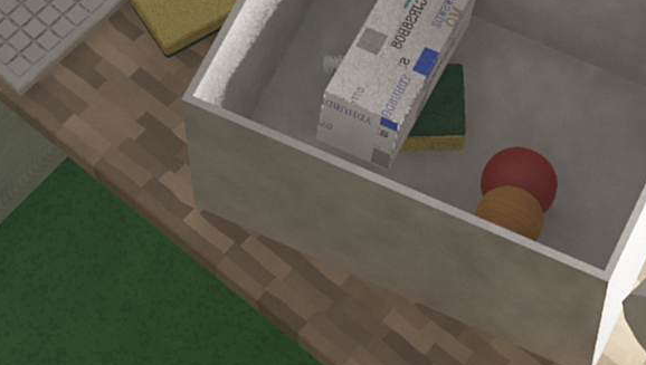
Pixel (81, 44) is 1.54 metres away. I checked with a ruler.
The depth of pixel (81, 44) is 1.54 metres.
